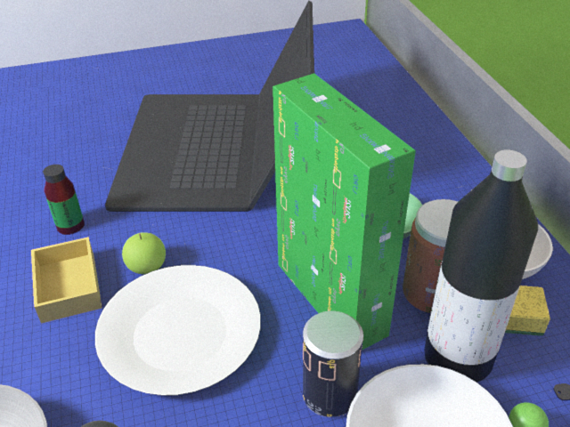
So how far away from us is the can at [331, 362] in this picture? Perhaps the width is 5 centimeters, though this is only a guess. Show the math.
Physical size ≈ 6.3 cm
Edge pixels: (303, 364), (360, 364)
Size in pixels = 360 − 303 = 57 px
Focal length ≈ 640 px
Distance from the camera = focal length × physical size ÷ size in pixels = 640 × 6.3 ÷ 57 = 70.7 cm
